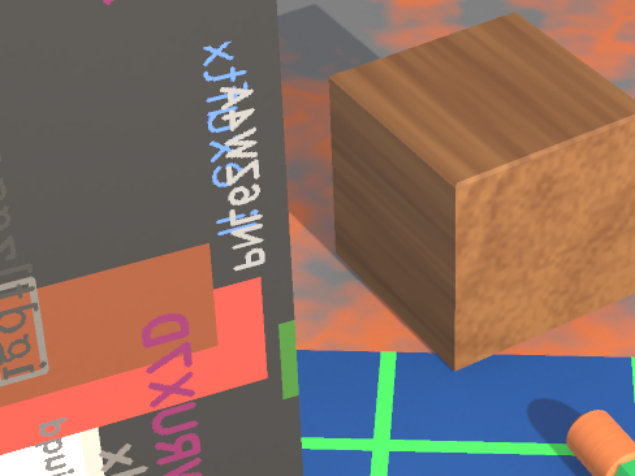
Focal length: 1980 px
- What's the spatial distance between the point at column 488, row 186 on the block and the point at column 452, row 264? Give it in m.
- Approximately 0.015 m
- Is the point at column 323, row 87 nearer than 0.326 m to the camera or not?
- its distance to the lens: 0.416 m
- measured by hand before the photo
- No
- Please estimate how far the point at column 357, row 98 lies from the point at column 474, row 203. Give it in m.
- Approximately 0.032 m
